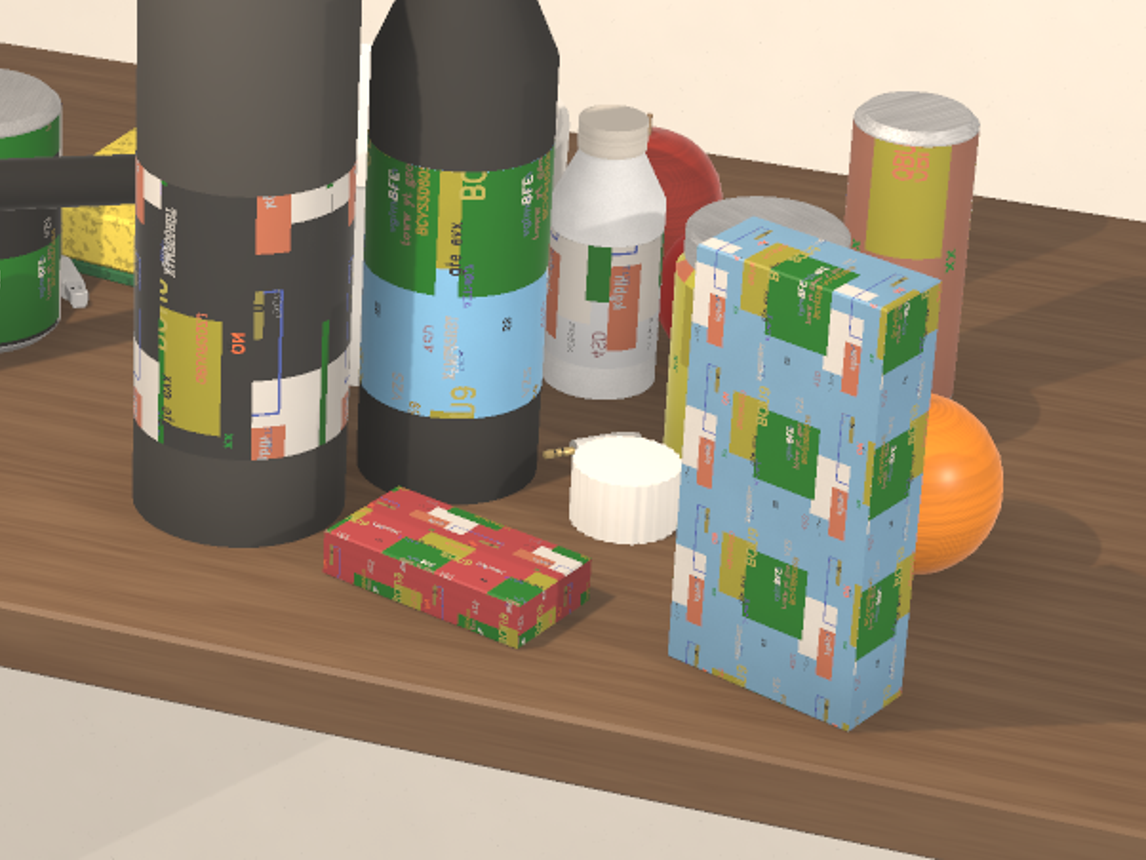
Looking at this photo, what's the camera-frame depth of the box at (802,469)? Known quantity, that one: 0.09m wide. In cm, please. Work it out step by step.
Physical size ~ 9.0 cm (from the question)
Edge pixels: (681, 462), (920, 486)
Size in the image = sqrt((920 - 681)**2 + (486 - 462)**2) = 240 px
Focal length ~ 4170 px
Depth = focal length * physical size / size in the image = 4170 * 9.0 / 240 = 156.4 cm
